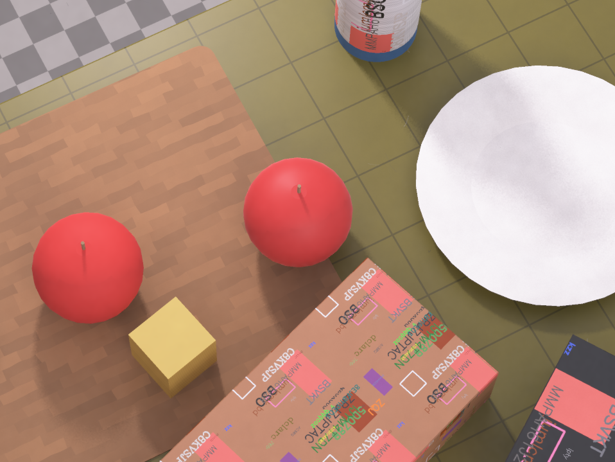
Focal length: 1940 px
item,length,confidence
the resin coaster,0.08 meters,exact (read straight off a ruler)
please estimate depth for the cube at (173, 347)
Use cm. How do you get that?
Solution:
Real size ≈ 5.2 cm
Edge pixels: (145, 369), (200, 324)
Size in pixels = √((200 - 145)² + (369 - 324)²) = 71 px
Depth = focal length · real size / size in pixels = 1940 · 5.2 / 71 = 142.1 cm
